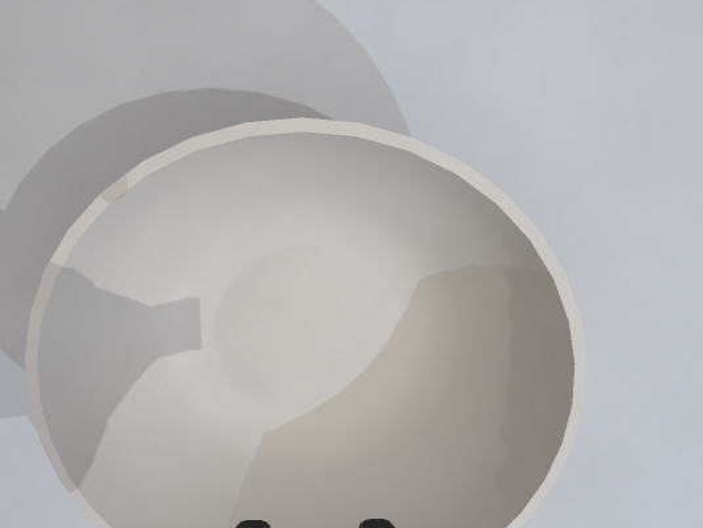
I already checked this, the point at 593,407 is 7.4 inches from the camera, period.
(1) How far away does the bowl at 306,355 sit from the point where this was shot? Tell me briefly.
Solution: The depth at the bowl at 306,355 is 6.9 inches.
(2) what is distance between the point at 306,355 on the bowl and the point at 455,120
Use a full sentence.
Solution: Measured point to point, the point at 306,355 on the bowl and the point at 455,120 are 2.8 inches apart.
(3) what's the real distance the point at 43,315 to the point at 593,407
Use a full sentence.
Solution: Measured in 3D, the distance from the point at 43,315 to the point at 593,407 is 5.7 inches.
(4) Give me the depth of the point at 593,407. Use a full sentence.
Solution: Measured from the camera, the point at 593,407 is 7.4 inches away.
